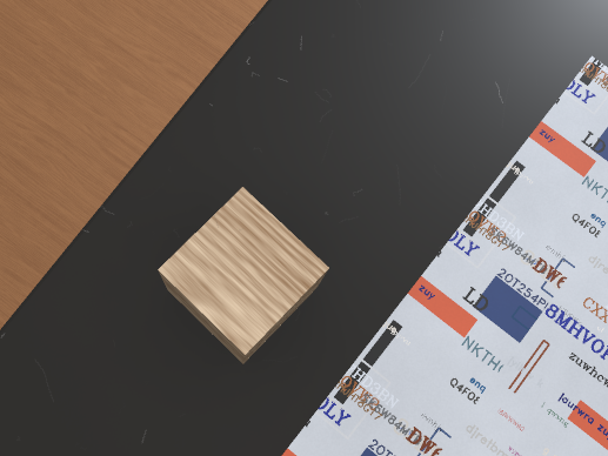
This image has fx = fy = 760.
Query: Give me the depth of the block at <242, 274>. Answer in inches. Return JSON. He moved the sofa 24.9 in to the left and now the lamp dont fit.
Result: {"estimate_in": 9.9}
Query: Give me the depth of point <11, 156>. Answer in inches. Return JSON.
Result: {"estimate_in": 46.1}
